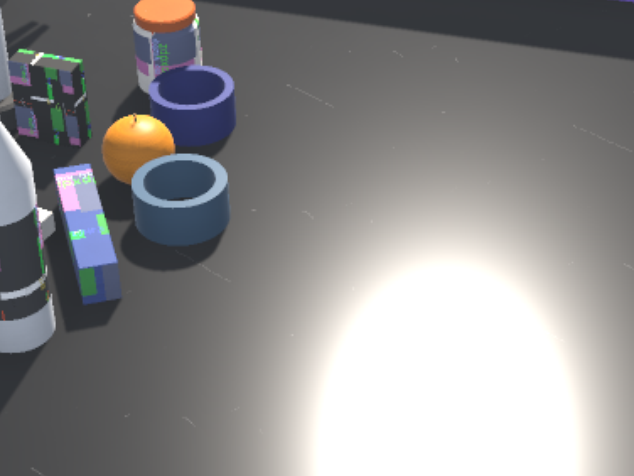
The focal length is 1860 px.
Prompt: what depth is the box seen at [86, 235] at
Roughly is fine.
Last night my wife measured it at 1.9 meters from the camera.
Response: 1.9 meters.

